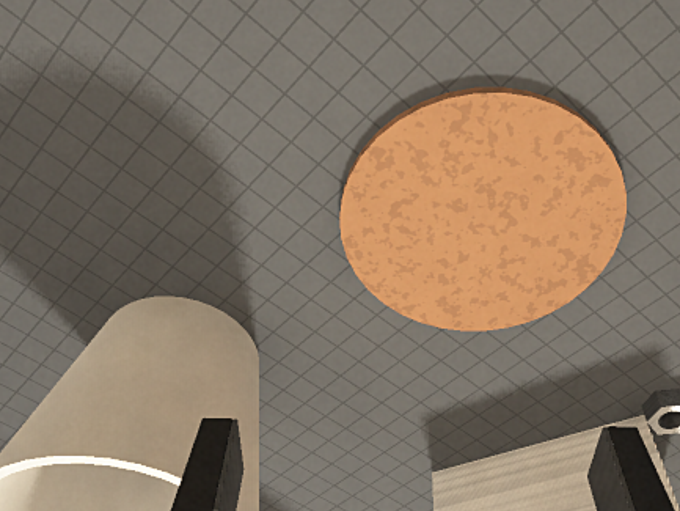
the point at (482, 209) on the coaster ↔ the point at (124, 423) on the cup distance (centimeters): 12
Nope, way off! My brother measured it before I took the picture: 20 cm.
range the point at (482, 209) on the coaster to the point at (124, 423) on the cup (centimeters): 20
